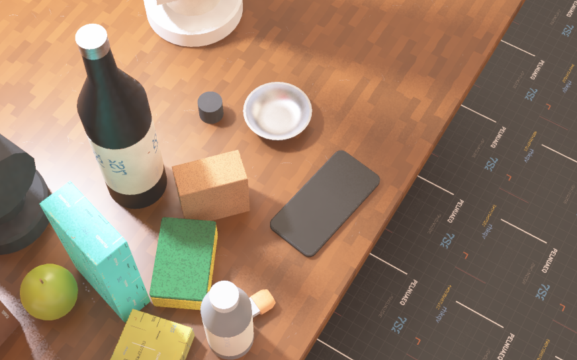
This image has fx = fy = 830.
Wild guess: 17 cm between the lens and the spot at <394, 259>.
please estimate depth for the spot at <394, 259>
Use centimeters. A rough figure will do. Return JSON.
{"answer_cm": 168}
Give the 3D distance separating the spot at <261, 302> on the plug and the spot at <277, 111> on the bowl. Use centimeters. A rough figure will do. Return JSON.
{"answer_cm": 27}
